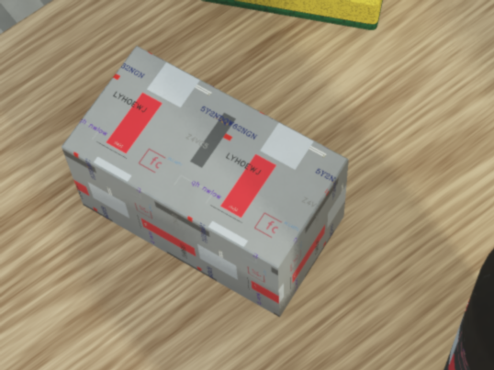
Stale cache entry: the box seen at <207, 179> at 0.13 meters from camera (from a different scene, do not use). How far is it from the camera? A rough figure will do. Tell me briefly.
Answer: The box seen at <207, 179> sits 0.63 meters from the camera.
